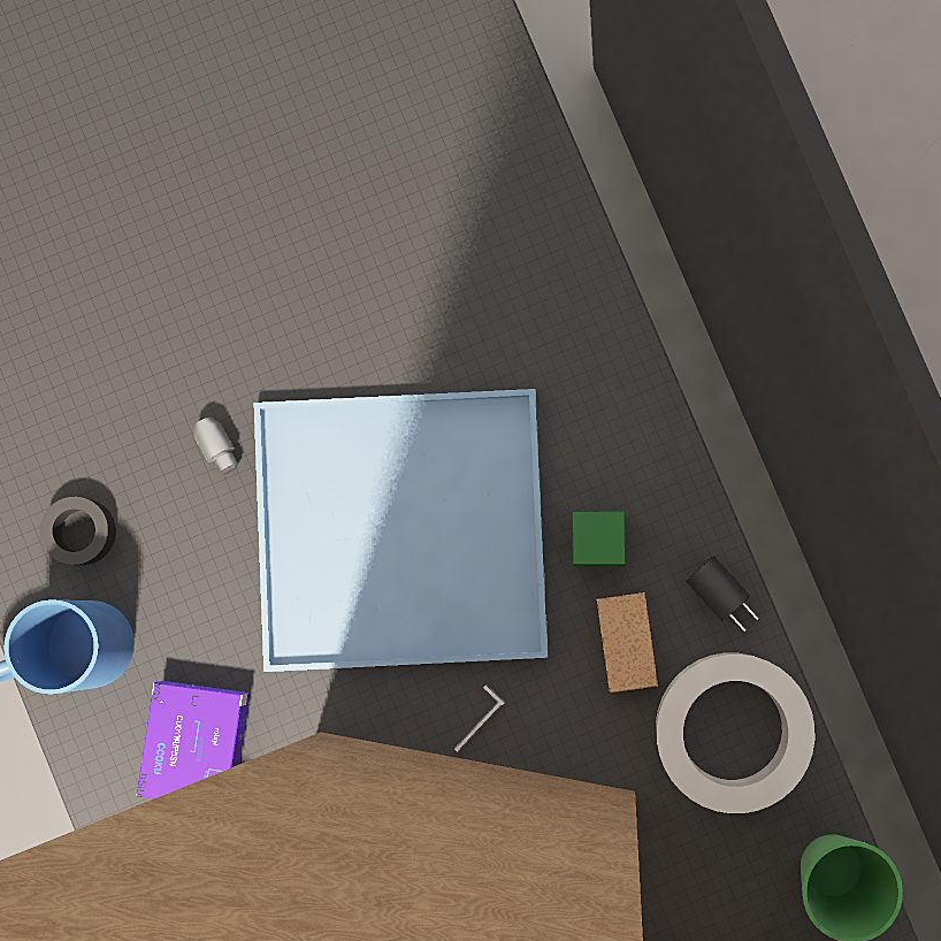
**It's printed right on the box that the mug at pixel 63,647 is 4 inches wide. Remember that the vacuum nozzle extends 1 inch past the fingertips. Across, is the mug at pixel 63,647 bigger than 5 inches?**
No

